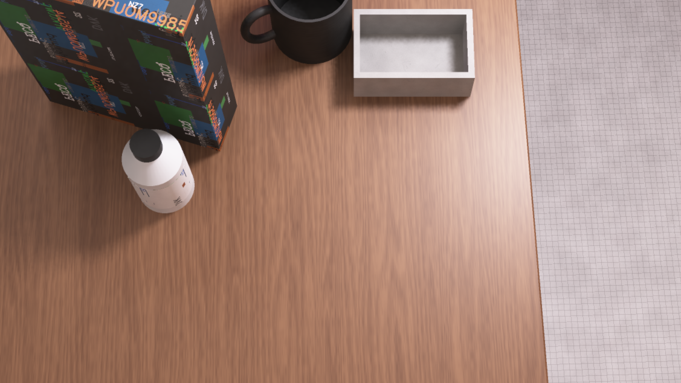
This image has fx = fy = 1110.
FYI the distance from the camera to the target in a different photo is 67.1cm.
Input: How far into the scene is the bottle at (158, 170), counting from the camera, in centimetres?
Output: 108
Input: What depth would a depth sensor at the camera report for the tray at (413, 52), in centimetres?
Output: 122.6
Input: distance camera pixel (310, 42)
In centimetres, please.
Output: 117.6
